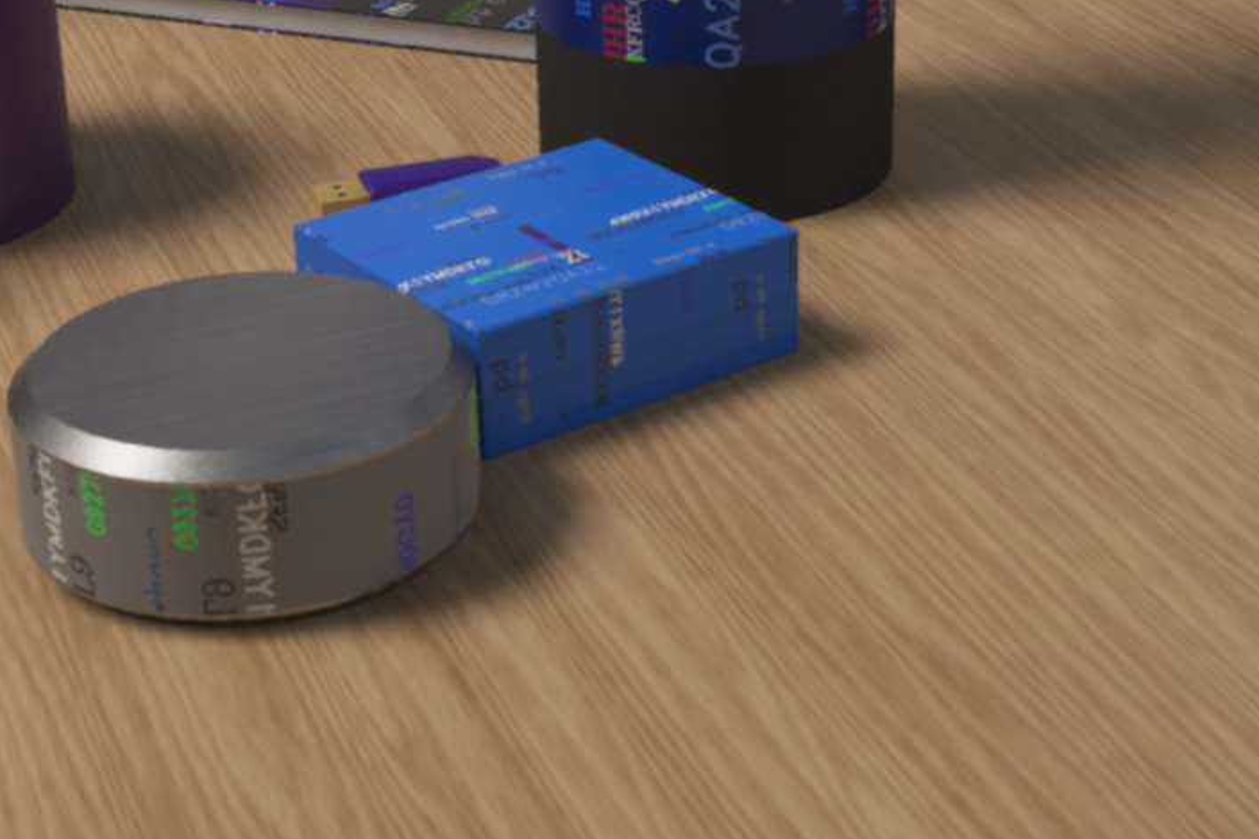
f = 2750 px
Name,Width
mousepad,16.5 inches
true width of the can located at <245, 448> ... 3.2 inches
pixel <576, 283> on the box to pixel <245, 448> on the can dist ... 3.9 inches
